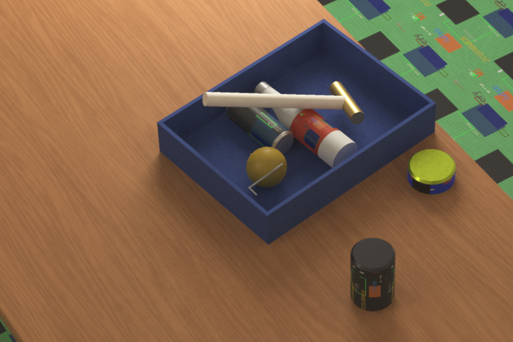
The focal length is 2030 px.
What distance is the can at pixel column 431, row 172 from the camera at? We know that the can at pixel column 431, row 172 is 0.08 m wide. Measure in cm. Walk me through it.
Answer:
Actual size: about 8.0 cm (from the question)
Endpoints: (407, 172), (455, 172)
Size in pixels = 455 - 407 = 48 px
Depth = focal length * actual size / size in pixels = 2030 * 8.0 / 48 = 338.3 cm
